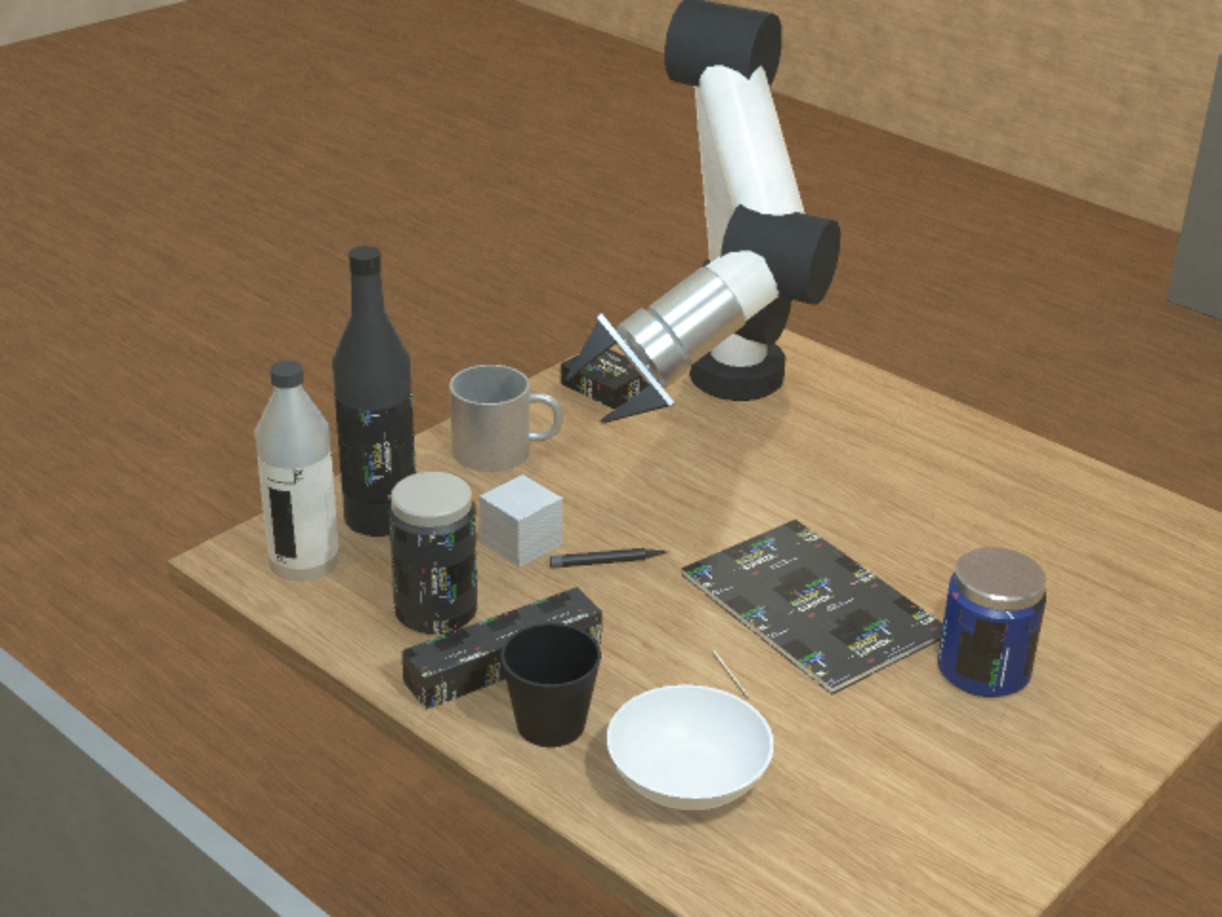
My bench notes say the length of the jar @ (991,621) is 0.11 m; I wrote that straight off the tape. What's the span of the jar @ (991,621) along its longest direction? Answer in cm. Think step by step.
True size ≈ 11.0 cm (given)
There's nothing to calculate: the length is 11.0 cm.
